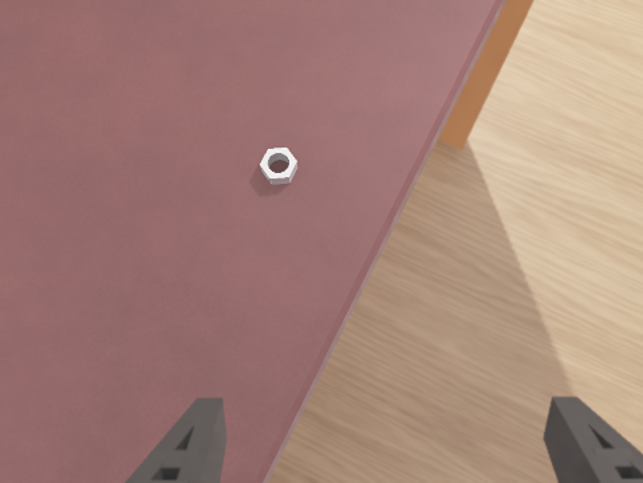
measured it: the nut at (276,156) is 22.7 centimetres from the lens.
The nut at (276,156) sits 22.7 centimetres from the camera.
